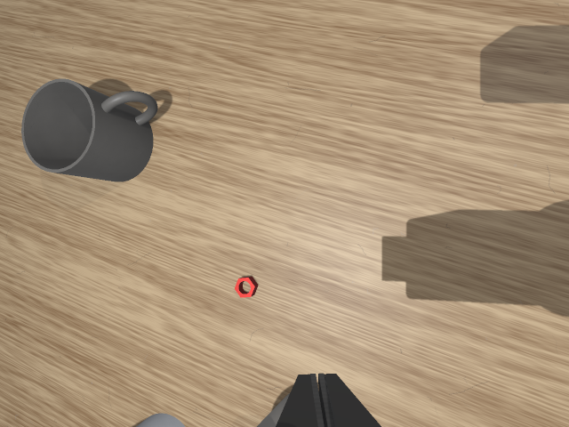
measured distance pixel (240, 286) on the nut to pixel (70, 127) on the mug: 25.8 centimeters
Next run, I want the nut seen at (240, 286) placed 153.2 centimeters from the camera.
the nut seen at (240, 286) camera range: 37.9 centimeters
